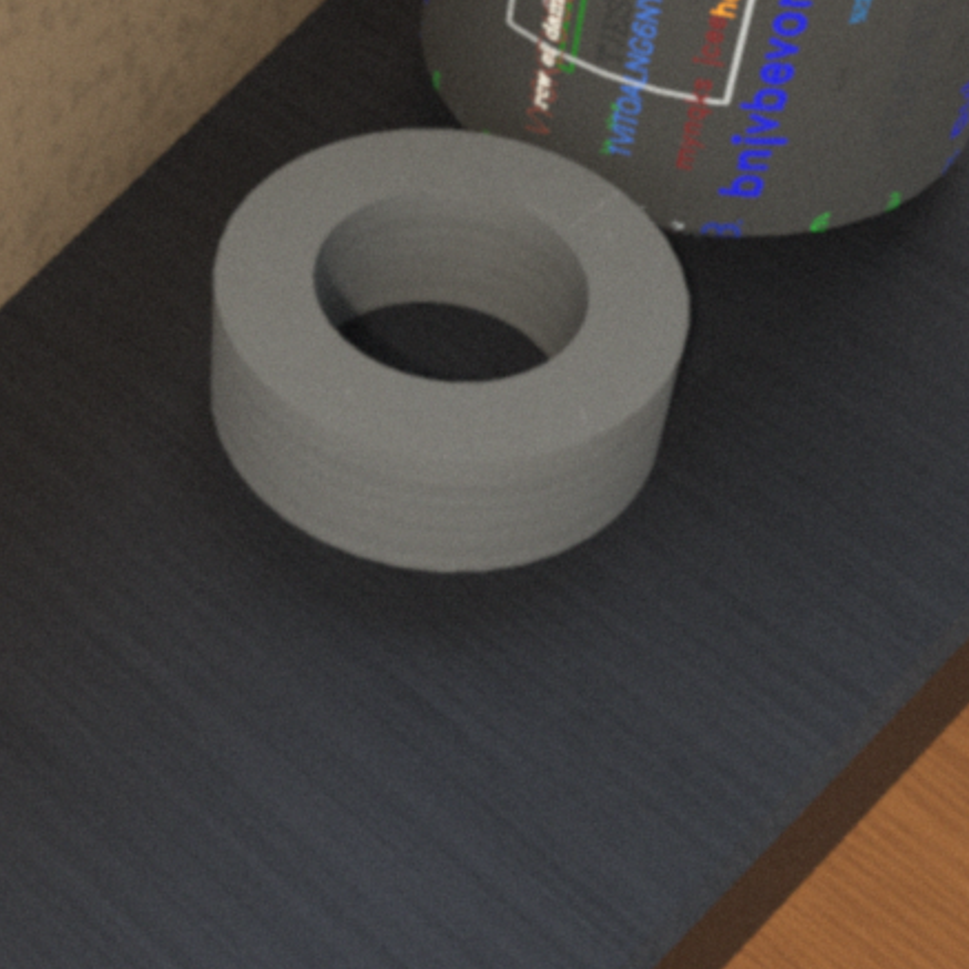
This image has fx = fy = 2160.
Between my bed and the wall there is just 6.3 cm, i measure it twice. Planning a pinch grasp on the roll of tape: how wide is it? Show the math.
Depth ≈ 24.3 cm
Endpoints: (214, 343), (679, 357)
Apparent span = √((679 − 214)² + (357 − 343)²) = 465 px
Real span = depth × apparent span / focal length = 24.3 × 465 / 2160 = 5.2 cm
